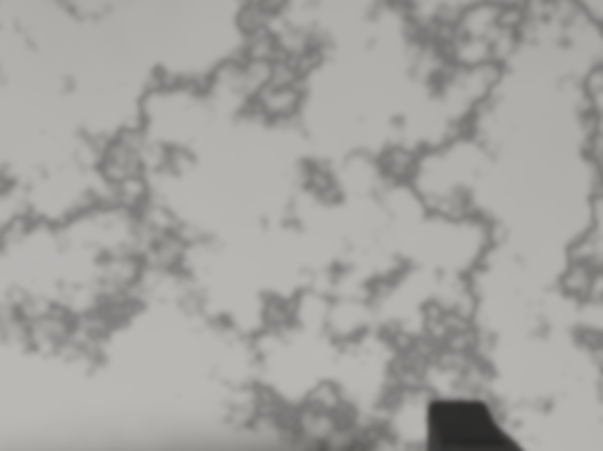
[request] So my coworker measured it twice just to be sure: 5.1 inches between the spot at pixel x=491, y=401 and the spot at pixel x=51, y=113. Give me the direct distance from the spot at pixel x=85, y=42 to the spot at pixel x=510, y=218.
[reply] 4.3 inches
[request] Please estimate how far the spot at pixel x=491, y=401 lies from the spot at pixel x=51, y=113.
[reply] 5.1 inches
